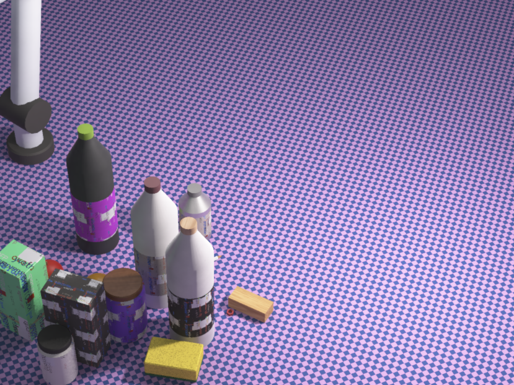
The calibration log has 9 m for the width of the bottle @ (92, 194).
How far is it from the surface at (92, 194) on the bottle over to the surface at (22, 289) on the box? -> It comes to 25 cm.
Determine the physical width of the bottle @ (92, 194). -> 9 m can't be right. It looks like about 9 cm.
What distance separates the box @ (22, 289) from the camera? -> I'd estimate 205 cm.
